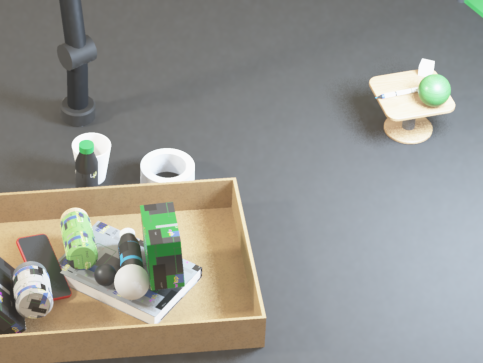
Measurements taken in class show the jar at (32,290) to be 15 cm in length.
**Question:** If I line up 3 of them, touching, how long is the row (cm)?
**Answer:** 45 cm

